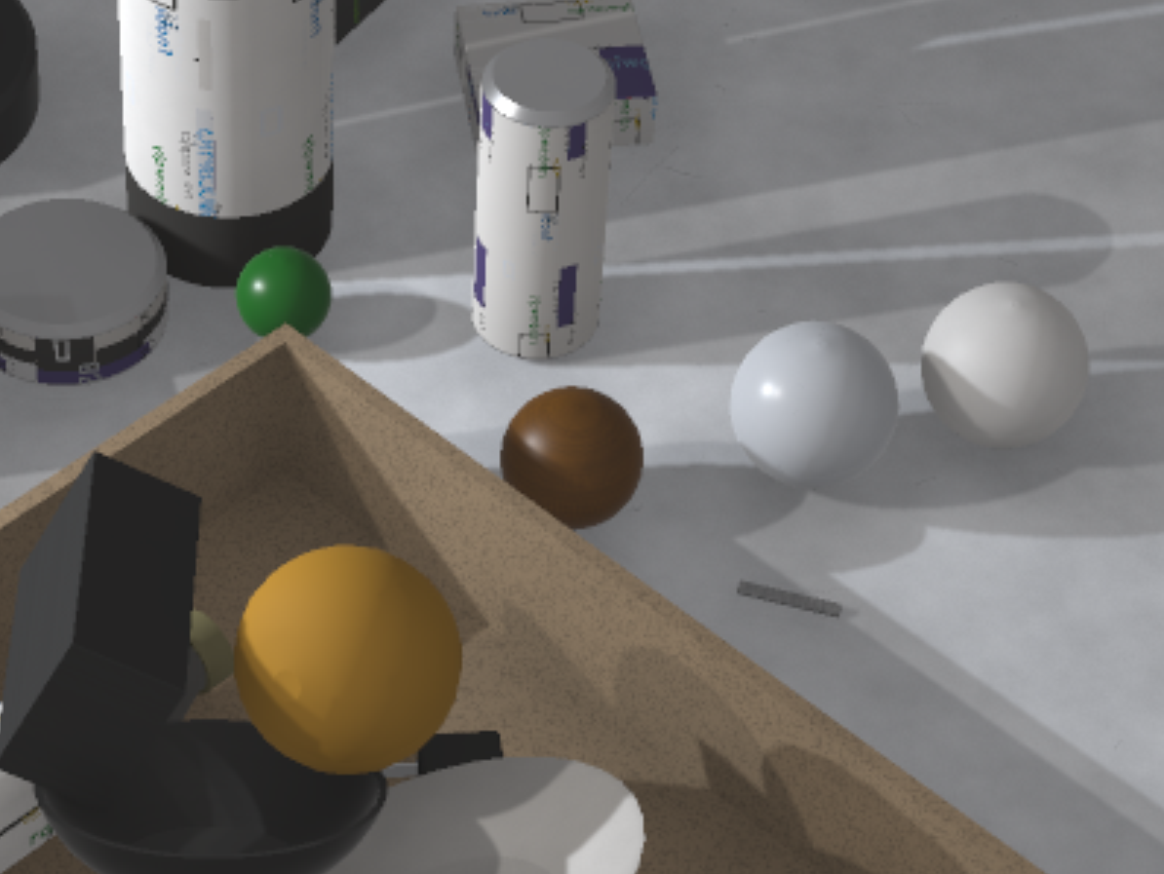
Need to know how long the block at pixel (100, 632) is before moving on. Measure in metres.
0.13 m.
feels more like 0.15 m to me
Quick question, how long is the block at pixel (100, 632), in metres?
0.13 m.
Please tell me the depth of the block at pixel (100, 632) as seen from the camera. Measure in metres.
1.41 m.
